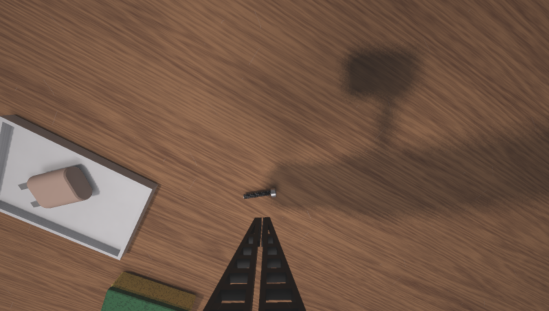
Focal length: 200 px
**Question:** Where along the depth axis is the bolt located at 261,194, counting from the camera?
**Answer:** Roughly 225 millimeters

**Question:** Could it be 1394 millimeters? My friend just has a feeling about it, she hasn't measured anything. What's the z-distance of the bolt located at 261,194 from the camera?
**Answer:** Roughly 225 millimeters

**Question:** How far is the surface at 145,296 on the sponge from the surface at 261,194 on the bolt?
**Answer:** Roughly 202 millimeters

